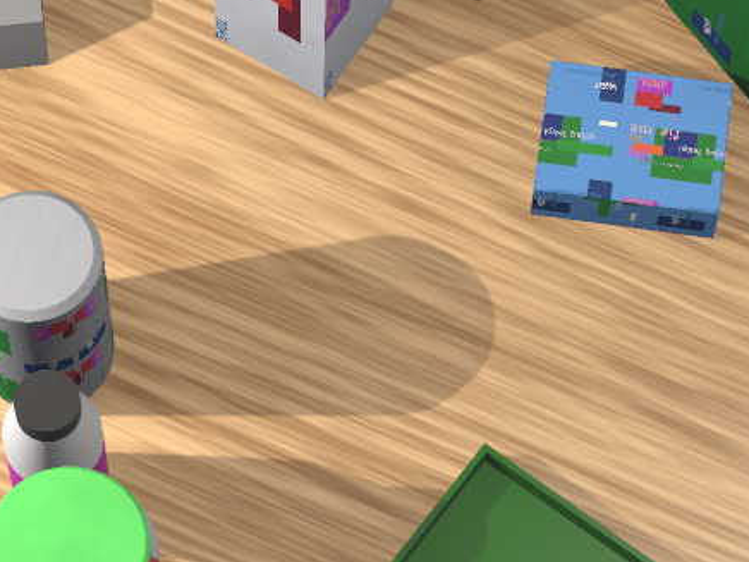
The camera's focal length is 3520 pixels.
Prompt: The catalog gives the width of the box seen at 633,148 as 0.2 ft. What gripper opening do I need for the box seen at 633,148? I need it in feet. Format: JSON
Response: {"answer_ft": 0.2}

